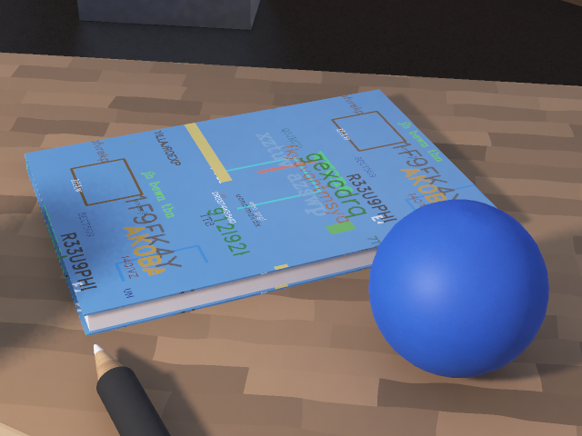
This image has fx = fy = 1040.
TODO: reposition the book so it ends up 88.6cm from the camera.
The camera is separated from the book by 50.7cm.
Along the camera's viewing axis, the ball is 38.3cm out.
